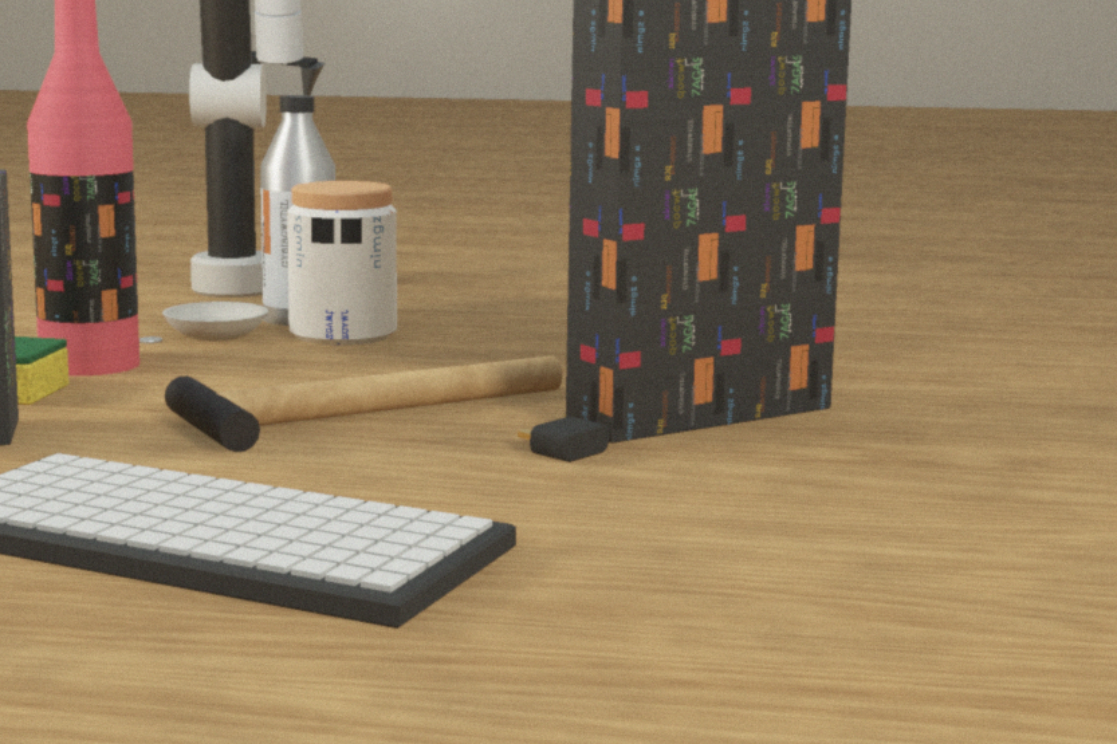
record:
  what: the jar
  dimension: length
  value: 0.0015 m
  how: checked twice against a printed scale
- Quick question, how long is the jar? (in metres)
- It looks closer to 0.131 m, so I'd double-check that 0.0015 m.
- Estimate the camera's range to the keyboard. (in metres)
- ~0.859 m.
